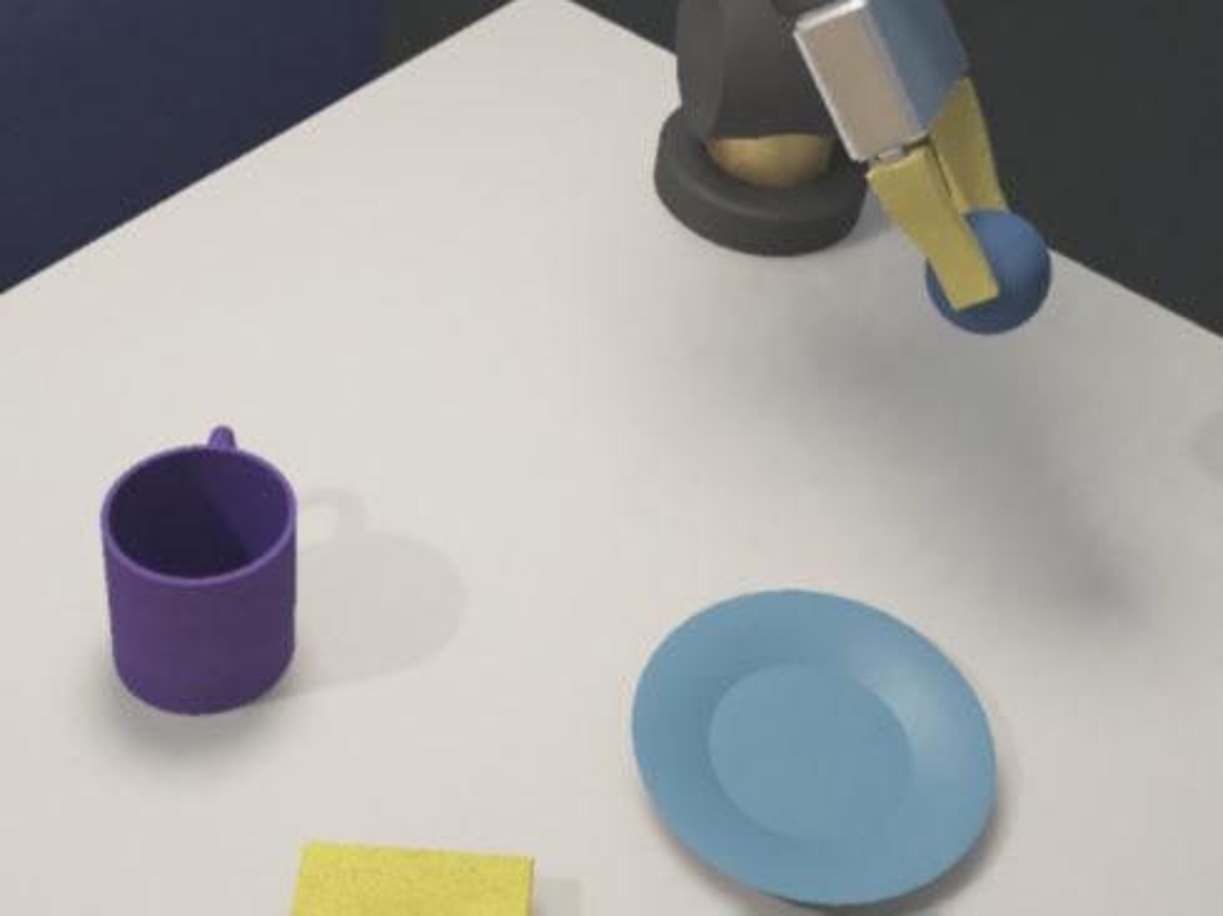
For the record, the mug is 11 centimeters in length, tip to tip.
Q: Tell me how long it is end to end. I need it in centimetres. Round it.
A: 11 centimeters
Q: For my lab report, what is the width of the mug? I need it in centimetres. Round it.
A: 7 centimeters
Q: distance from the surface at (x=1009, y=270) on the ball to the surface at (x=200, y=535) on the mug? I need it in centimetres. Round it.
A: 36 centimeters
